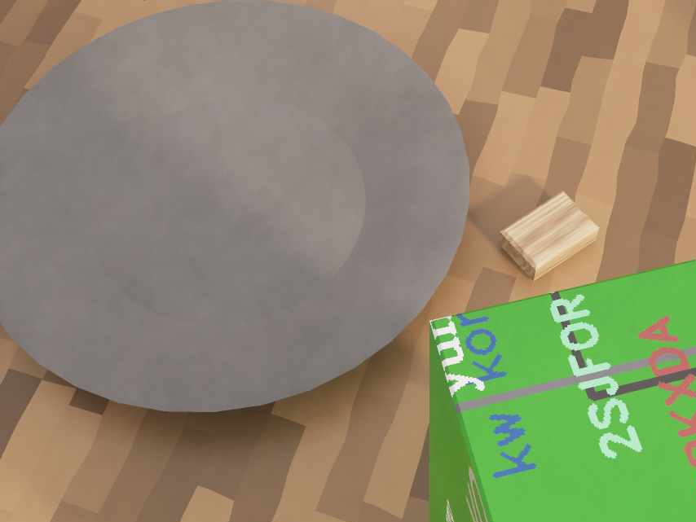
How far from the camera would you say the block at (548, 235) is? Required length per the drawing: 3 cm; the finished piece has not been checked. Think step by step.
True span ~ 3.5 cm
Edges: (513, 258), (583, 211)
Span in the image = sqrt((583 - 513)**2 + (258 - 211)**2) = 84 px
Focal length ~ 950 px
Depth = focal length * true span / span in the image = 950 * 3.5 / 84 = 39.6 cm
